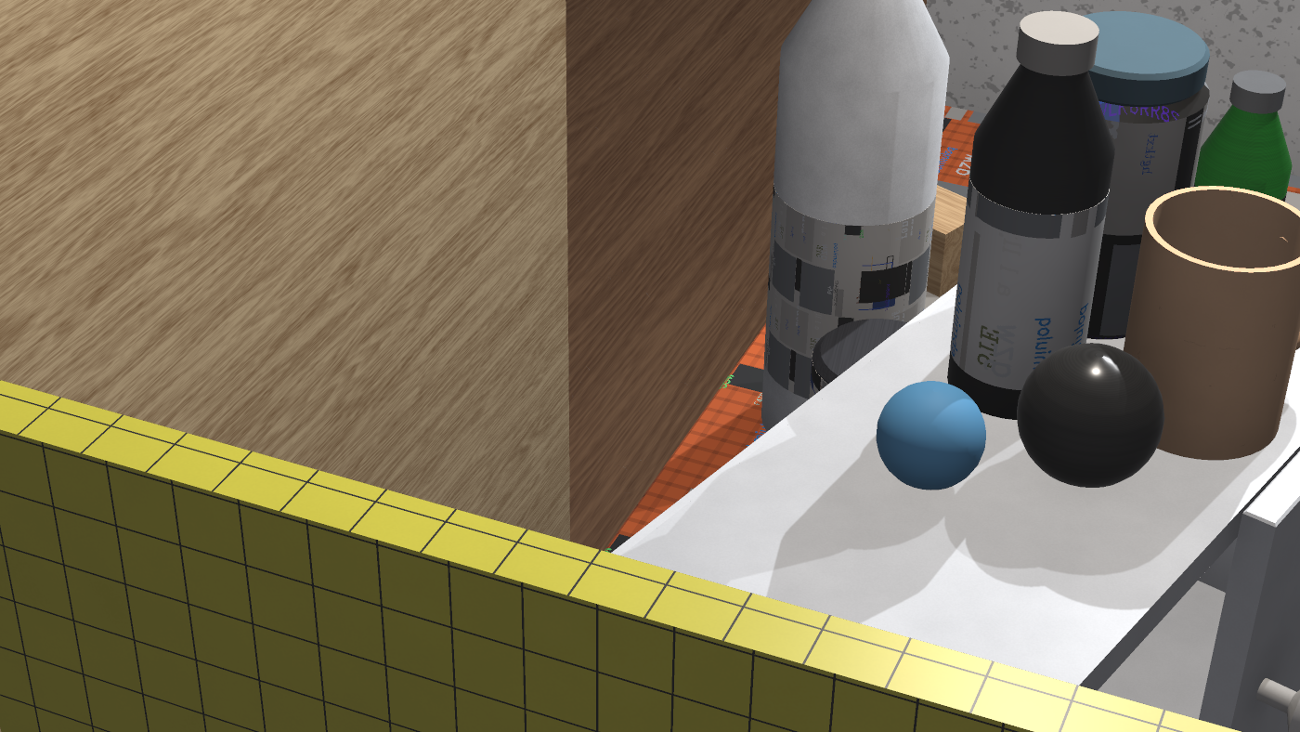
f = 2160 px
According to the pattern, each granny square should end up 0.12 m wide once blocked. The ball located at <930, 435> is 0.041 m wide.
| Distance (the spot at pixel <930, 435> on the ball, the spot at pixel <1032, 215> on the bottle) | 0.094 m |
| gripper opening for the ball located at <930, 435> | 0.041 m |
